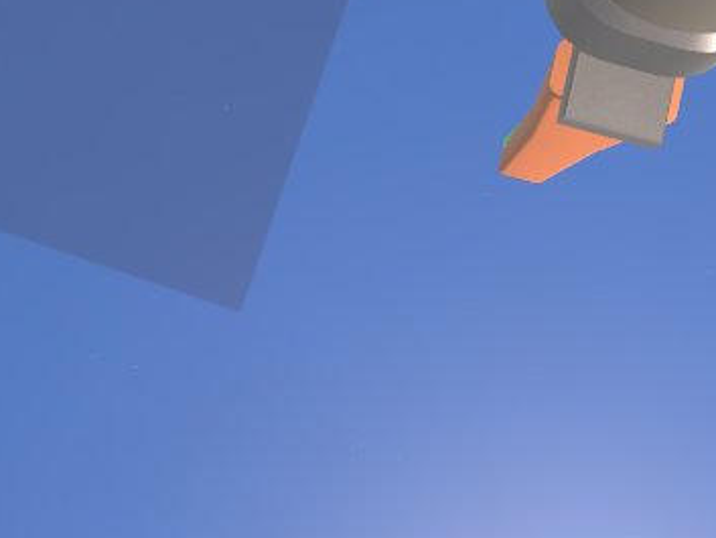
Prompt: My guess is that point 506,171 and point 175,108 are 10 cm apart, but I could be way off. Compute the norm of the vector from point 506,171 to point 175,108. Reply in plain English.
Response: That's roughly 77 cm.

